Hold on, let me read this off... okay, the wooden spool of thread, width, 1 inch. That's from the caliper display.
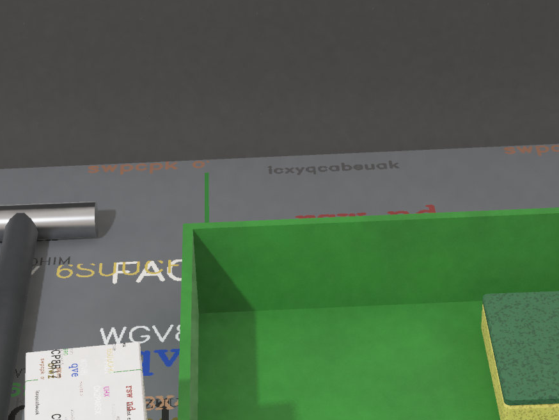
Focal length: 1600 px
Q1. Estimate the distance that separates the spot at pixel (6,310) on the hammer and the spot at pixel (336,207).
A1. 10.9 inches

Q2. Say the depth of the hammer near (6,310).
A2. 42.9 inches

